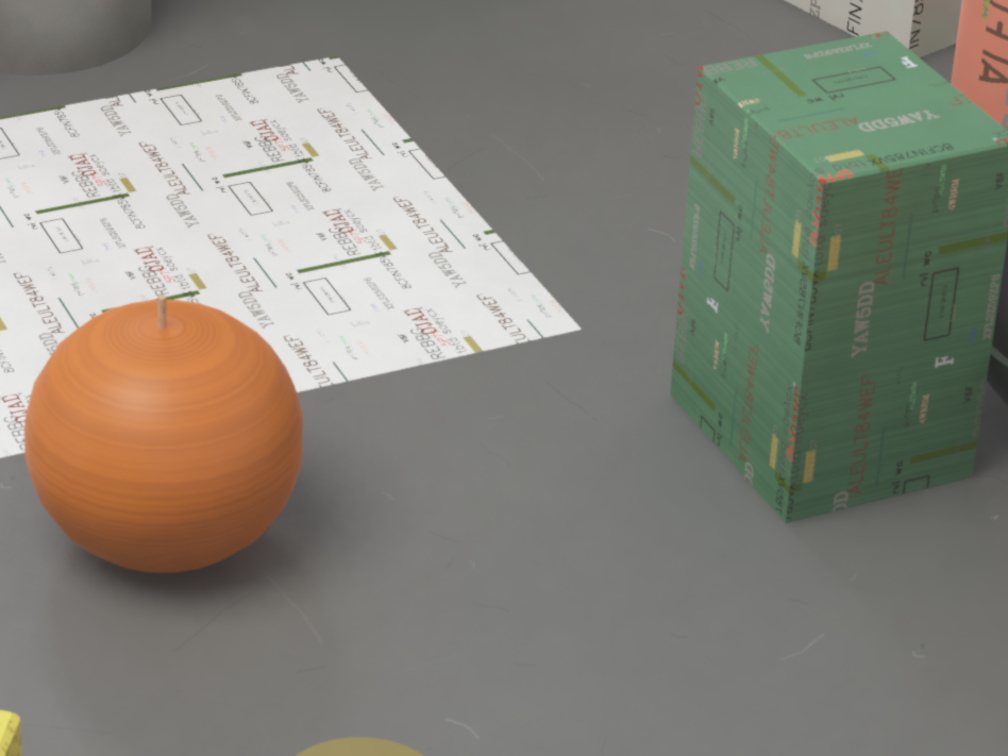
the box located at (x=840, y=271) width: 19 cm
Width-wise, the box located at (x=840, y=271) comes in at 19 cm.
